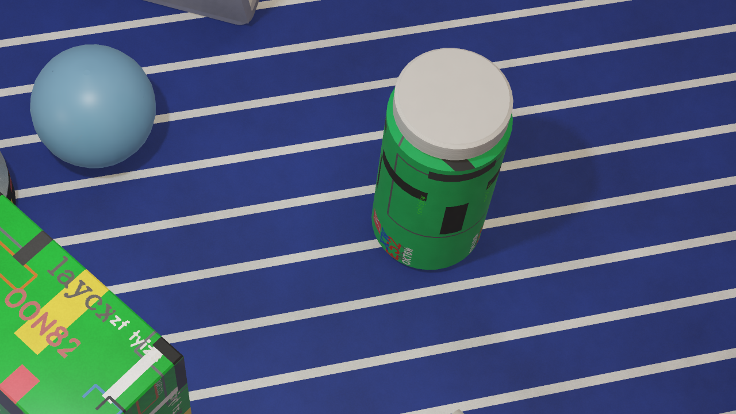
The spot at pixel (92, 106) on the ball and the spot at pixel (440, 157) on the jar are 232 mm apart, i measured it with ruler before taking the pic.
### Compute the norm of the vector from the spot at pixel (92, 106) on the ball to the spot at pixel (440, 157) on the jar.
232 mm

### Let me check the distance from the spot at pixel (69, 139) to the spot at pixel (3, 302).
270 mm

